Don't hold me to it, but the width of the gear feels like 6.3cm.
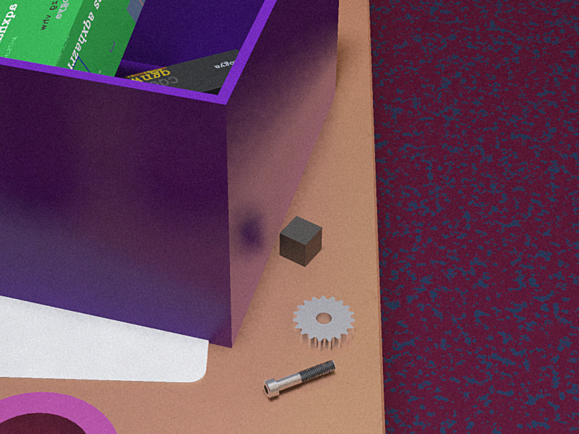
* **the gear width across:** 4.4cm.
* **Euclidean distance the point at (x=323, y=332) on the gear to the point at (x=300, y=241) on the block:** 8.2cm.
